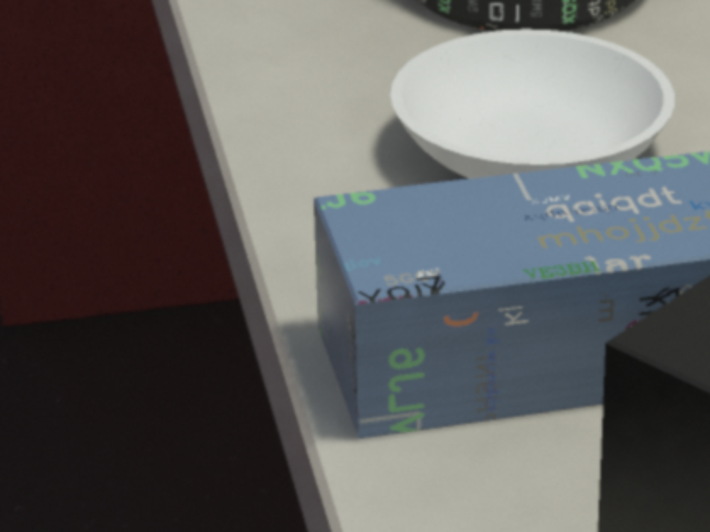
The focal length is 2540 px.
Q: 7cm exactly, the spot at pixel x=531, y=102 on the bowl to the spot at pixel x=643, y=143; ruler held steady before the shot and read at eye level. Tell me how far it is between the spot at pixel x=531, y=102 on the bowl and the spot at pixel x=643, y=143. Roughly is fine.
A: 7cm
